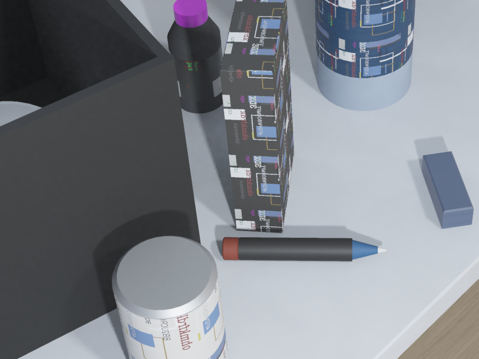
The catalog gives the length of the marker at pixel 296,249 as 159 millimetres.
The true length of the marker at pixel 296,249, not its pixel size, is 159 millimetres.
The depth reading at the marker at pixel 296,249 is 1094 millimetres.
